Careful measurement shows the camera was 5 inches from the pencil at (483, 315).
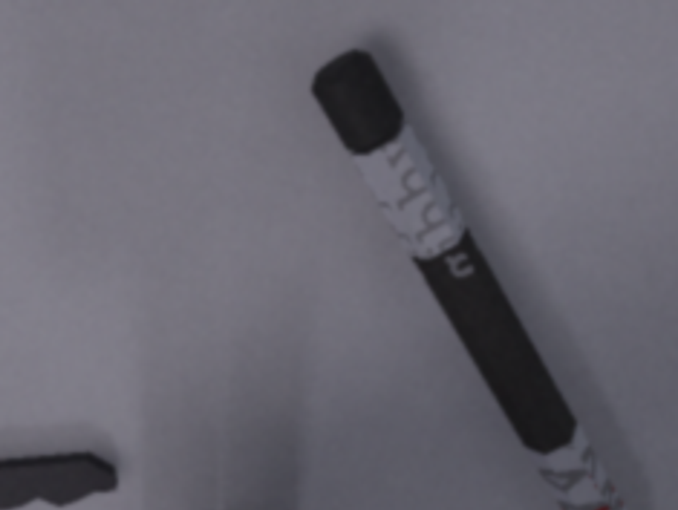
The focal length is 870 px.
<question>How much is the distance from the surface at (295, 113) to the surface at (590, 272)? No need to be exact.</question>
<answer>2 inches</answer>
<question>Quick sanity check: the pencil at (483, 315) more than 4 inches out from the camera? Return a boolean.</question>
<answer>true</answer>
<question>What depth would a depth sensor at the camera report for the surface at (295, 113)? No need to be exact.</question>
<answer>5 inches</answer>
